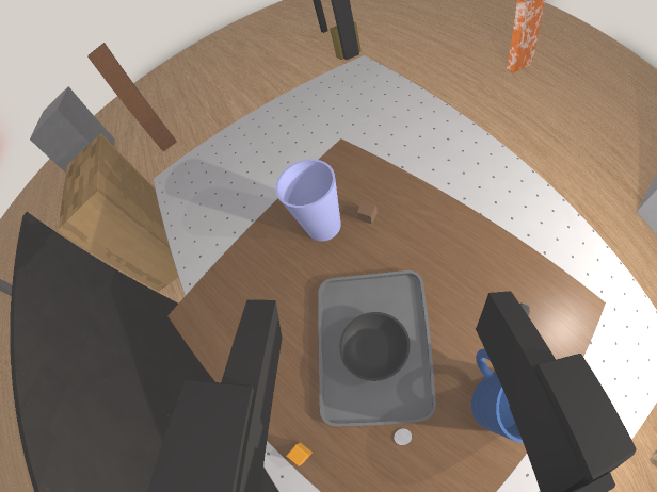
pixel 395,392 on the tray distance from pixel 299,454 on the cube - 5.5 in
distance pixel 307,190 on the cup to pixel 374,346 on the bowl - 9.2 in
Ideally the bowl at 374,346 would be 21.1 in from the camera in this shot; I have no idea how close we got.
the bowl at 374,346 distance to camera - 14.4 in
